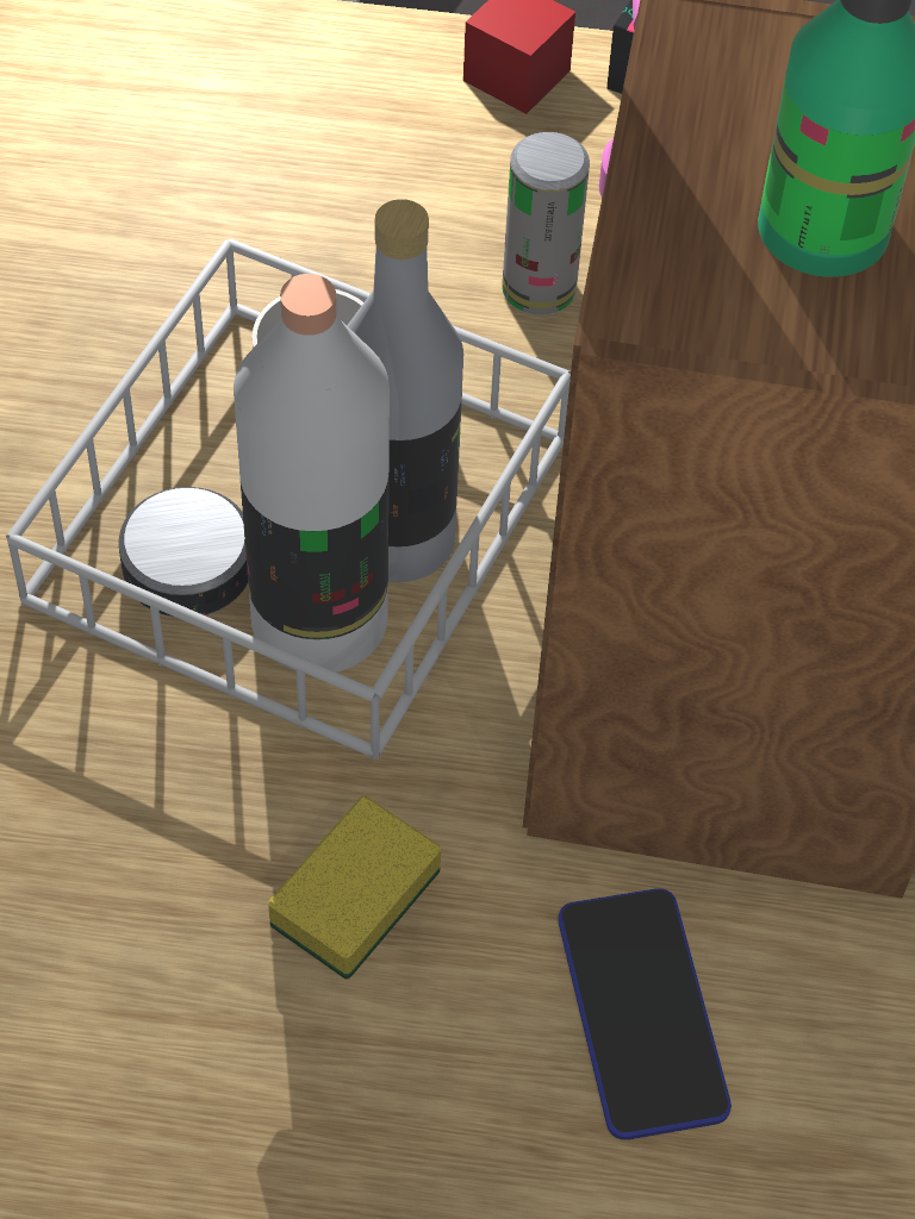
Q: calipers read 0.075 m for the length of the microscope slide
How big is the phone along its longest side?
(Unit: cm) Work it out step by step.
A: Depth ≈ 138.2 cm
Edges: (616, 895), (673, 1131)
Apparent size = √((673 − 616)² + (1131 − 895)²) = 243 px
Focal length ≈ 2390 px
Real size = depth × apparent size / focal length = 138.2 × 243 / 2390 = 14.1 cm
